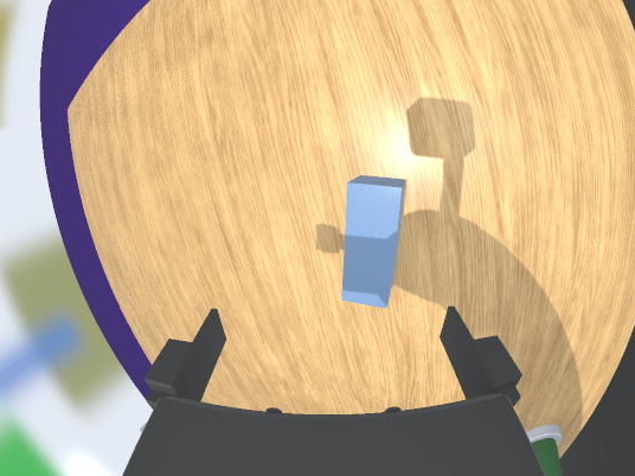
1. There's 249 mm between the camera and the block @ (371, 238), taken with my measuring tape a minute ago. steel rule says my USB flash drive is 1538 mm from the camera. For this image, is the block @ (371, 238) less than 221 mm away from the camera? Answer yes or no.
no
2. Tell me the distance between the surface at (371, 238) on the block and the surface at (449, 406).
186 mm
